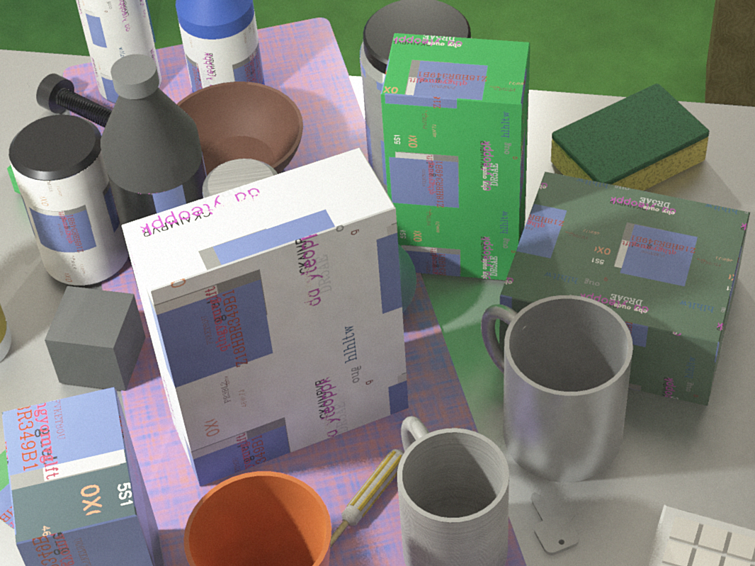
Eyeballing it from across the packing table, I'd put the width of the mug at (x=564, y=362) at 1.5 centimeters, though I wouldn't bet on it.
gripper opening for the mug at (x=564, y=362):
8.5 centimeters
